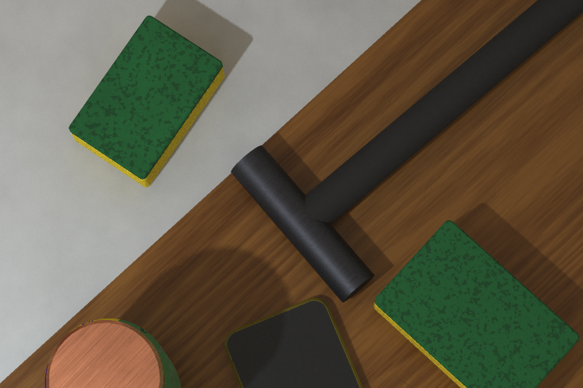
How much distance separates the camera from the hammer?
approx. 4.4 ft

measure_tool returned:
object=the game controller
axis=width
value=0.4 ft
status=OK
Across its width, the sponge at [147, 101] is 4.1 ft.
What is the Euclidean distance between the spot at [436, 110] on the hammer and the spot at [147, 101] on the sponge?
approx. 0.6 ft

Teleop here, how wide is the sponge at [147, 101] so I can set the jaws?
I think there's been a mix-up: it looks like 0.2 ft, not 4.1 ft.

